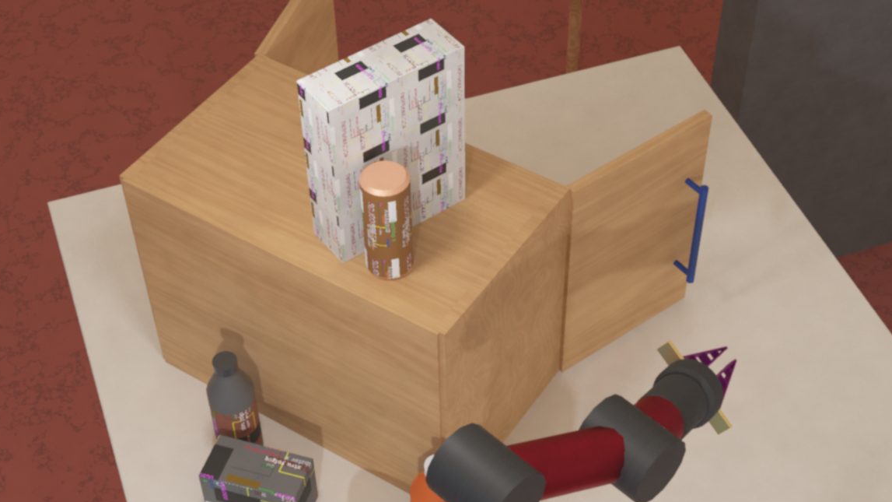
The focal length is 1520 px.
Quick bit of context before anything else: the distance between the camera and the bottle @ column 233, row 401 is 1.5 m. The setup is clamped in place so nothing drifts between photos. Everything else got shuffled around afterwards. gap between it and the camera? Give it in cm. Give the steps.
Depth ≈ 150.0 cm, as given
So the depth is 150.0 cm.
